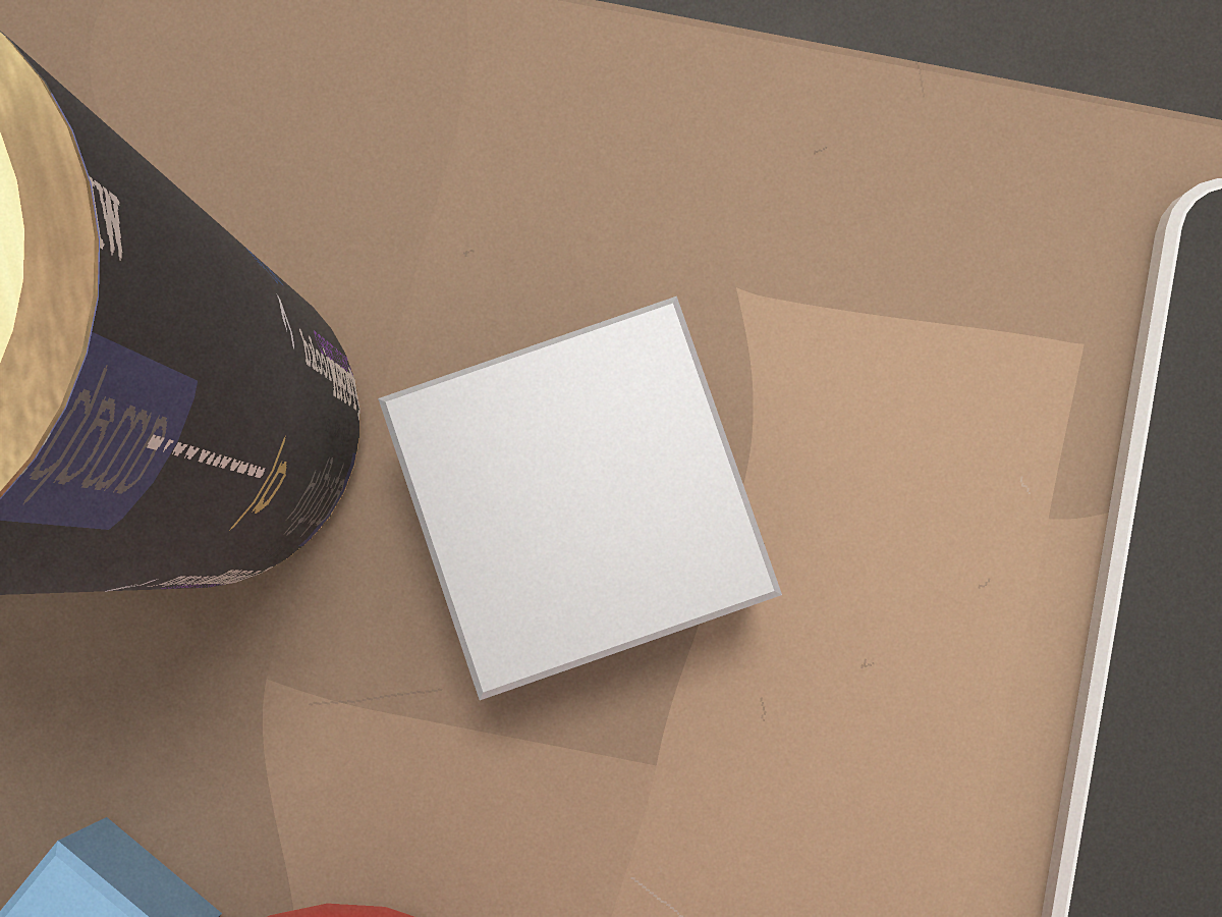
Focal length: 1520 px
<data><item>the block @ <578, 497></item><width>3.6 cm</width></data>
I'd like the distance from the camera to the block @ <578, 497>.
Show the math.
Actual size = 3.6 cm, as given
Endpoints: (429, 549), (728, 445)
Apparent size = √((728 - 429)² + (549 - 445)²) = 317 px
Depth = focal length × actual size / apparent size = 1520 × 3.6 / 317 = 17.3 cm
